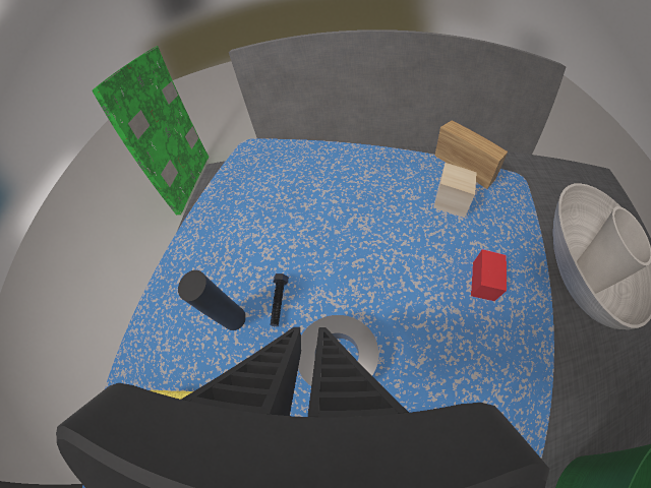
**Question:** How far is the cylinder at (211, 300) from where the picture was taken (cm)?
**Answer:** 16.5 centimetres

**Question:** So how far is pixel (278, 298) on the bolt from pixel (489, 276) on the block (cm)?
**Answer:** 18.1 centimetres

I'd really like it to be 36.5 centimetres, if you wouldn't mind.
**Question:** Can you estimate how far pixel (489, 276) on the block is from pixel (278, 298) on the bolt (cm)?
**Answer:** 18.1 centimetres

